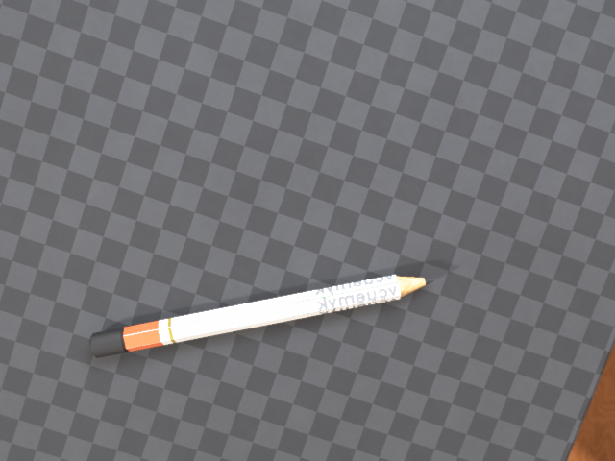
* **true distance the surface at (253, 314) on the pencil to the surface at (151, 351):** 4.3cm
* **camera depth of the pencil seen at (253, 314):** 26cm
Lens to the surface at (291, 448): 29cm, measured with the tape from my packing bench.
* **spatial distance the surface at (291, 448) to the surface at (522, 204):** 13.6cm
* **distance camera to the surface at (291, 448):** 29cm
